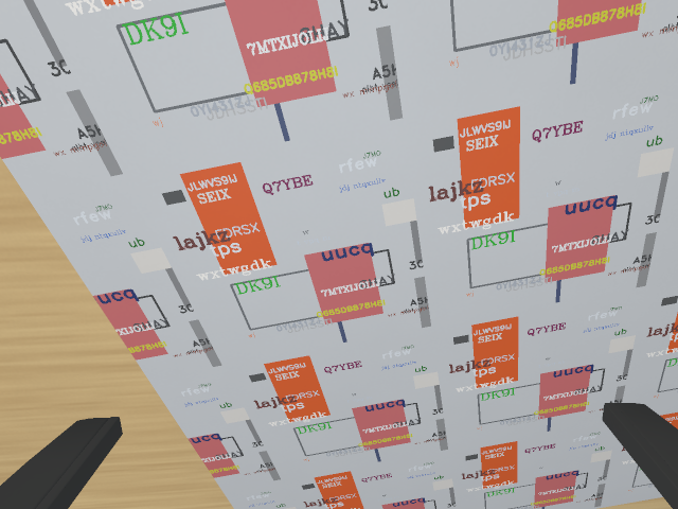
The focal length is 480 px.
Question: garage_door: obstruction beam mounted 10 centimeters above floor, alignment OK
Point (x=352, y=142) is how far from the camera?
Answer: Approximately 11 centimeters

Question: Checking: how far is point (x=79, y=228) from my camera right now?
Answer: Approximately 12.1 centimeters

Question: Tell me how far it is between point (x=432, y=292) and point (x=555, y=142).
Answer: Approximately 5.1 centimeters

